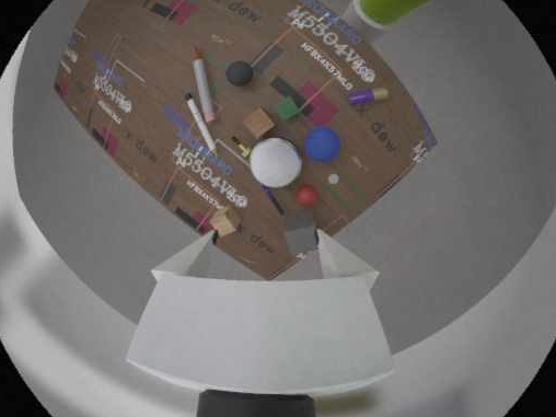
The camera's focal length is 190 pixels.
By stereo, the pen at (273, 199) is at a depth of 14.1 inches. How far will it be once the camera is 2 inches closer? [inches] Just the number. 12.1
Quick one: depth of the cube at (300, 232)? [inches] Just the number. 13.1
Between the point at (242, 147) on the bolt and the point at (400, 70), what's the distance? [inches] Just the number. 39.7
